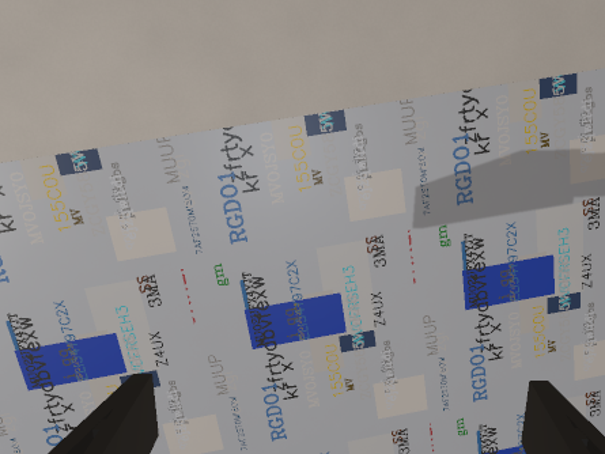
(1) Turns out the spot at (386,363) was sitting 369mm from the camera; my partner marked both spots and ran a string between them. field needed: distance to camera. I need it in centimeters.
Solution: 36.9 cm
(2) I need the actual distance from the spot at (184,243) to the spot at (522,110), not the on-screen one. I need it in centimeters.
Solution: 20.7 cm
